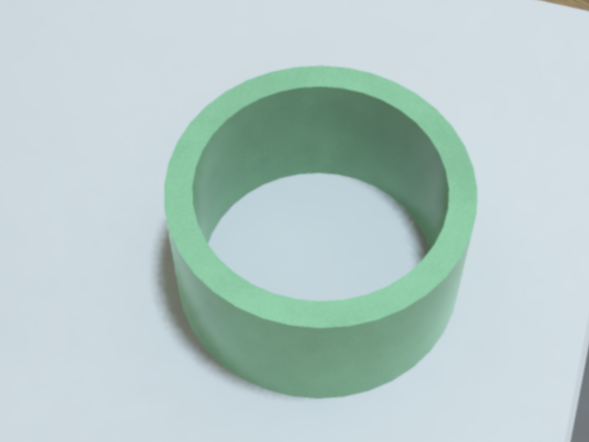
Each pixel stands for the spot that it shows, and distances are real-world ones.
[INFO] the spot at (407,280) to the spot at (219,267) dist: 5.3 centimeters
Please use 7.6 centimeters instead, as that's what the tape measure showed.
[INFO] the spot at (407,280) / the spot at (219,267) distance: 7.6 centimeters
